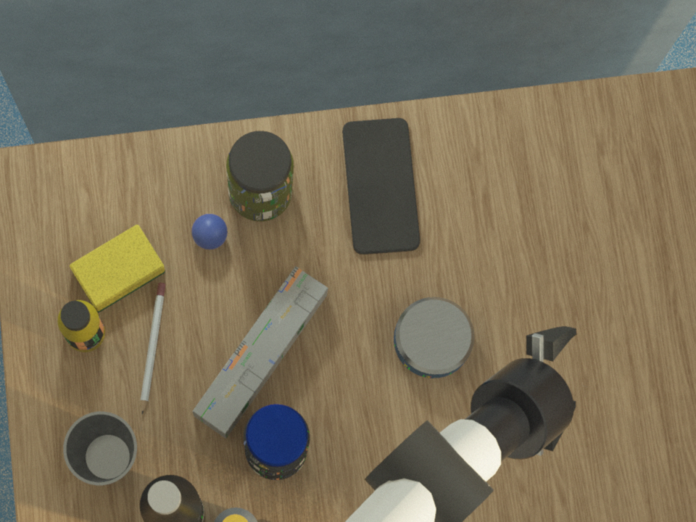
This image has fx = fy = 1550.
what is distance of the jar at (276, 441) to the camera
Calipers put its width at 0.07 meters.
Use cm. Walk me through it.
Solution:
Actual size = 7.0 cm (from the question)
Edges: (243, 441), (309, 441)
Size in the image = 309 - 243 = 66 px
Depth = focal length * actual size / size in the image = 1550 * 7.0 / 66 = 164.4 cm
